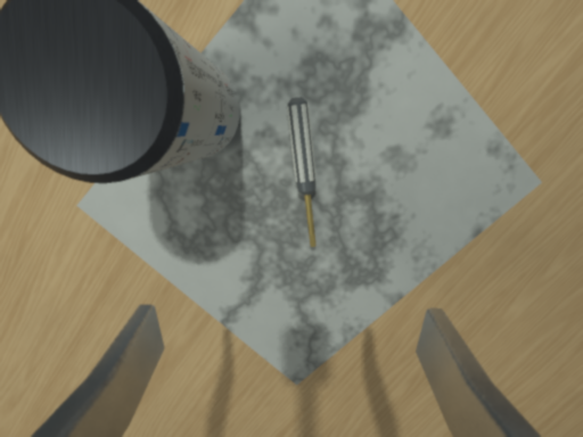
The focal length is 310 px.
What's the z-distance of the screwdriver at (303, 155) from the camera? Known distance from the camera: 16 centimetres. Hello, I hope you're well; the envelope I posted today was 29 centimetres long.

The answer is 16 centimetres.

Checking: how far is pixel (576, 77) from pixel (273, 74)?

Straight line: 15.4 centimetres.

